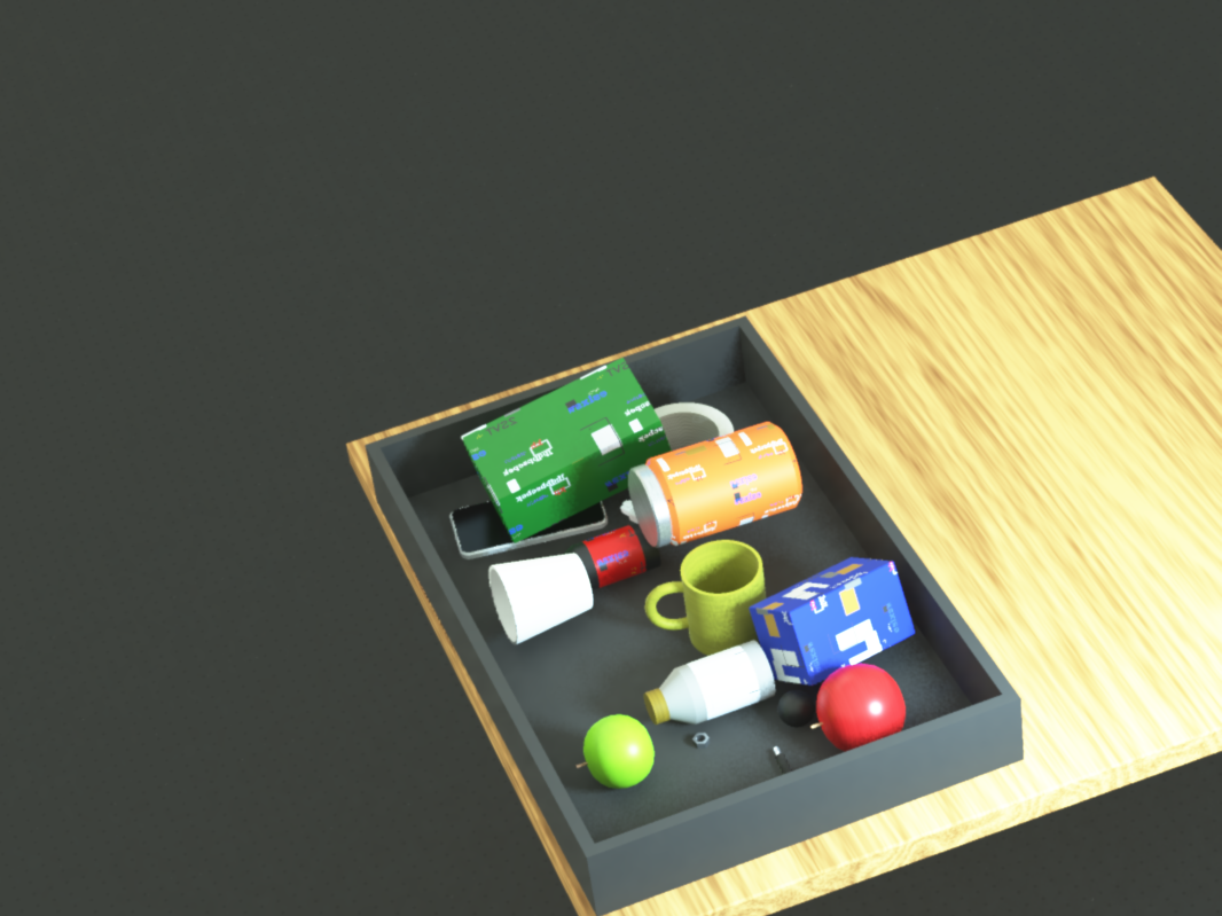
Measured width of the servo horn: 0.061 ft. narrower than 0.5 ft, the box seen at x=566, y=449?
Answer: yes
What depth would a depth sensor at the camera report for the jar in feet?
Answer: ~10.1 ft
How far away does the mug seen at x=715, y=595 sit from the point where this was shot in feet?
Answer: ~9.9 ft
